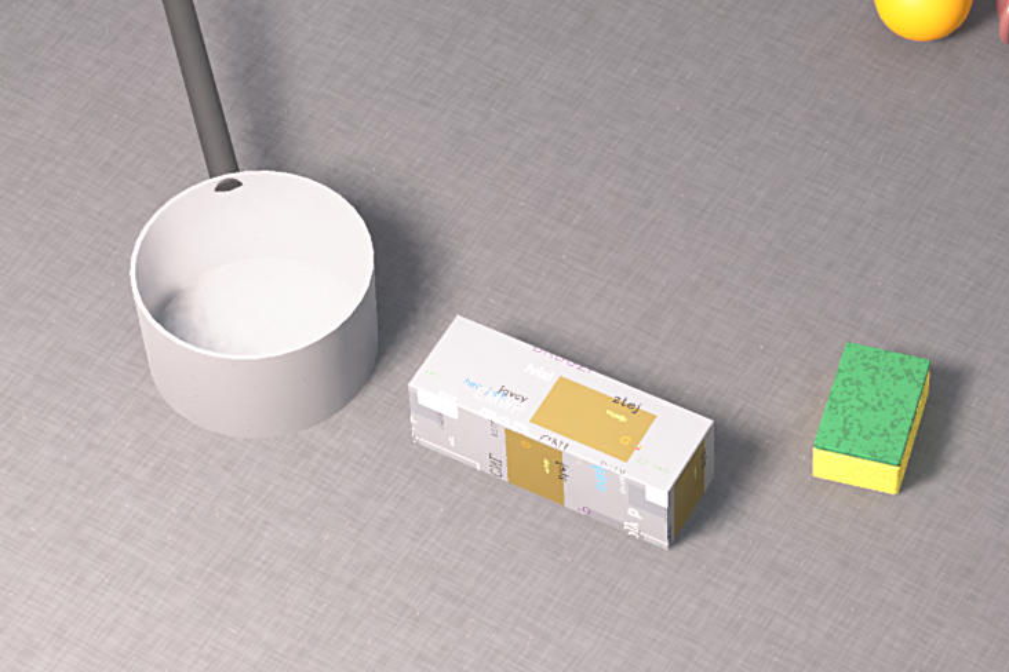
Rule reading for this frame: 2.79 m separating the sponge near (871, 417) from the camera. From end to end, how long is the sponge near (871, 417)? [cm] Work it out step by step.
Depth: about 279.0 cm (from the question)
Opposite edges: (851, 483), (891, 351)
Apparent size = sqrt((891 - 851)^2 + (483 - 351)^2) = 138 px
Focal length: about 3980 px
True size = depth * apparent size / focal length = 279.0 * 138 / 3980 = 9.7 cm
